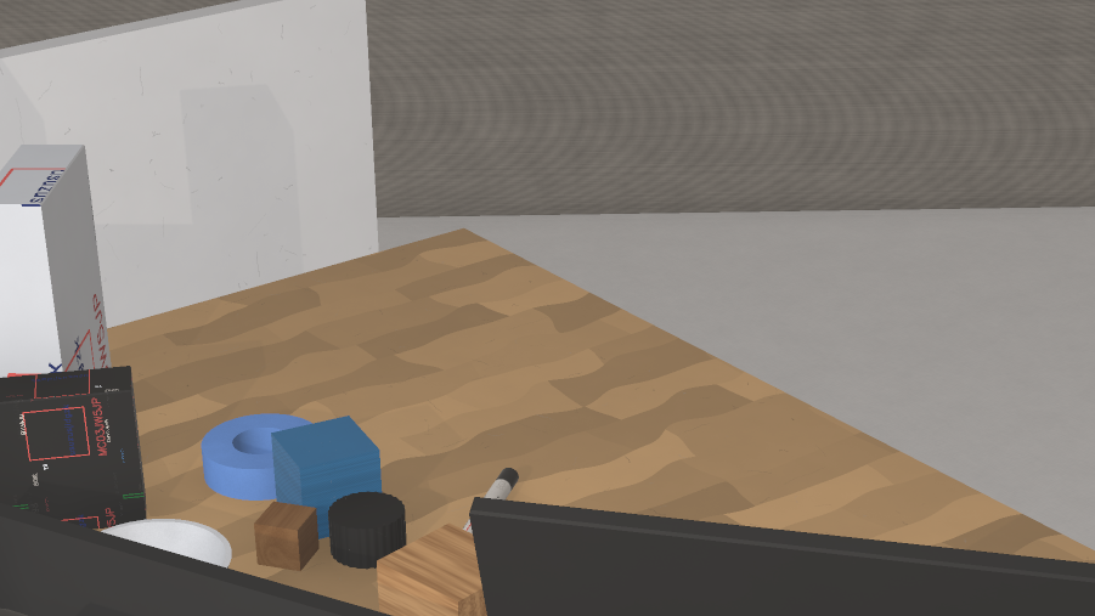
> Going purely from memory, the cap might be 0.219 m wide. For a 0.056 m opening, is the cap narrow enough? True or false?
True.
